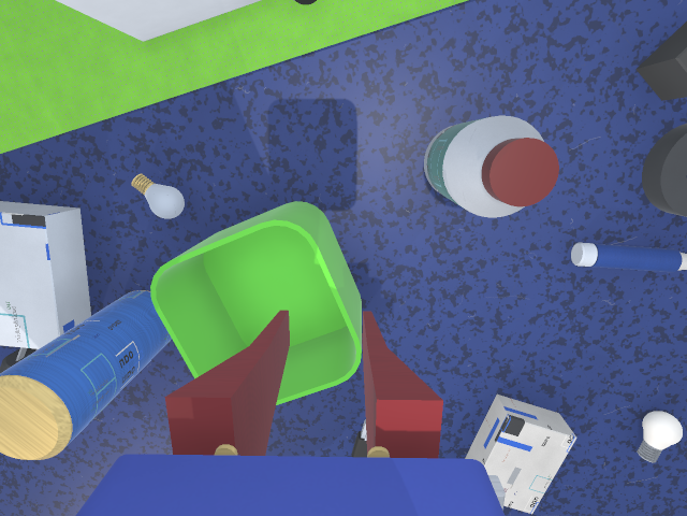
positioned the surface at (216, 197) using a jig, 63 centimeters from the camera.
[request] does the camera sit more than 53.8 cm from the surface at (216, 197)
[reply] yes
